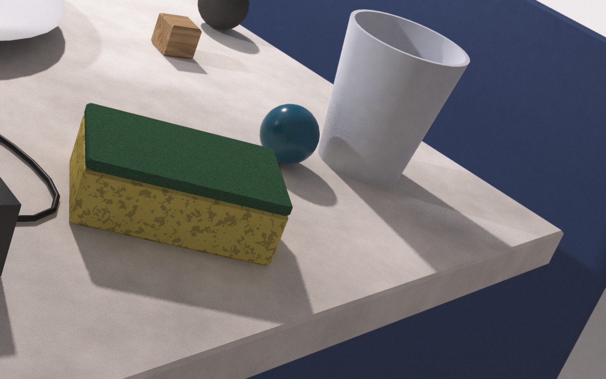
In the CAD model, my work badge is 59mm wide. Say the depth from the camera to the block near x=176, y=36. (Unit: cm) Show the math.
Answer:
Actual span ≈ 3.4 cm
Edge pixels: (154, 29), (197, 43)
Span in pixels = √((197 - 154)² + (43 - 29)²) = 45 px
Focal length ≈ 1170 px
Distance from the camera = focal length × actual span / span in pixels = 1170 × 3.4 / 45 = 88.4 cm
